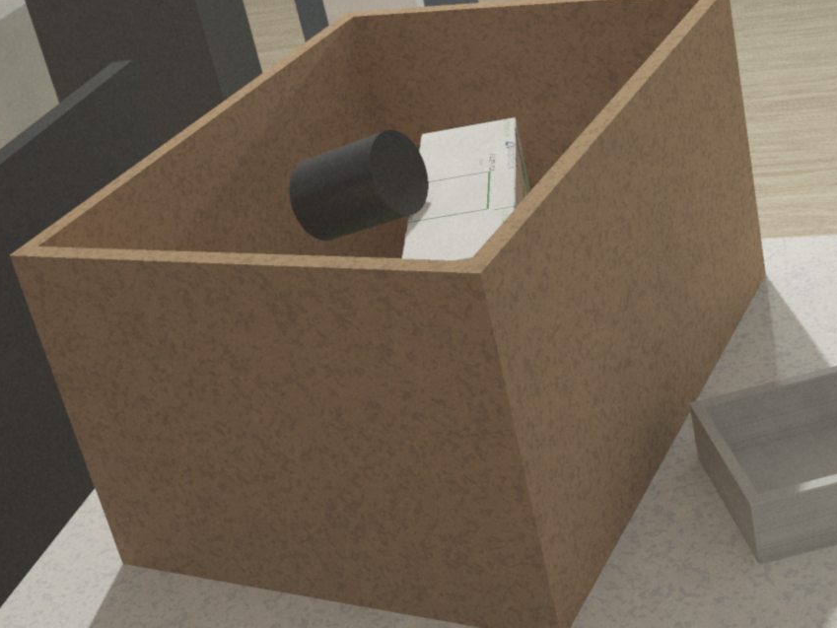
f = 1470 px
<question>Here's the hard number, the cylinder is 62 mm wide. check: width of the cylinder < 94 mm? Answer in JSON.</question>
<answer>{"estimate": true}</answer>
